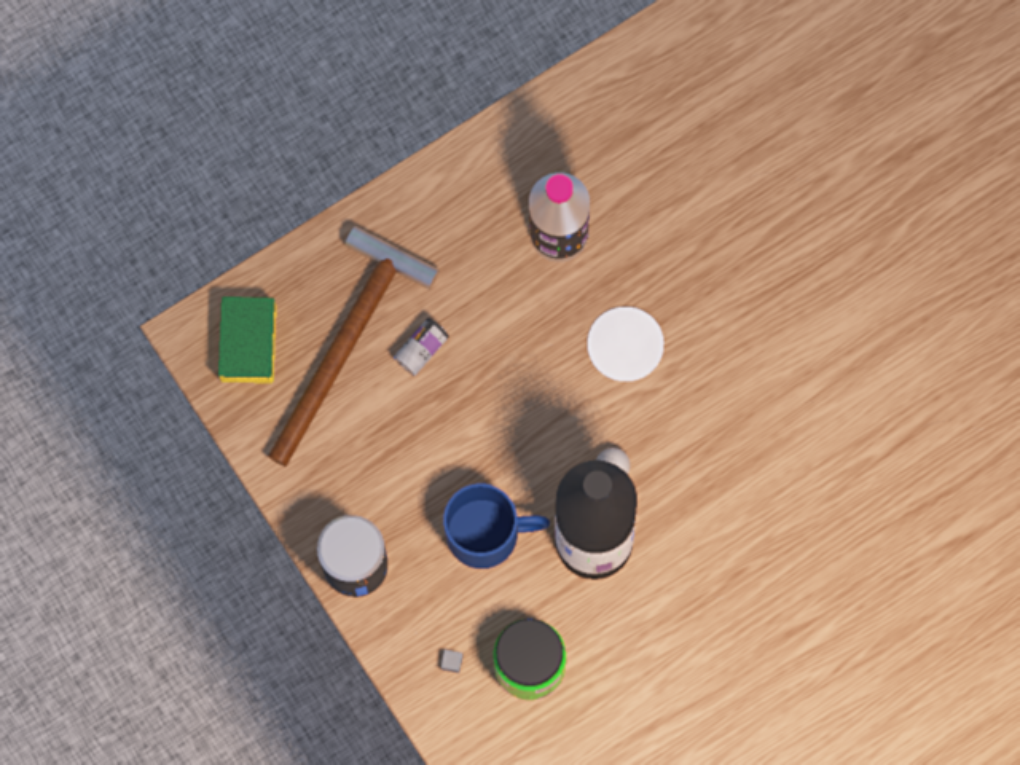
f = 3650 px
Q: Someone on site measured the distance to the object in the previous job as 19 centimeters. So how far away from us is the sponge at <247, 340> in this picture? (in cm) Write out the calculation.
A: Real size: about 9.9 cm
Edges: (247, 297), (247, 381)
Size in the image = 381 - 297 = 84 px
Depth = focal length * real size / size in the image = 3650 * 9.9 / 84 = 430.2 cm
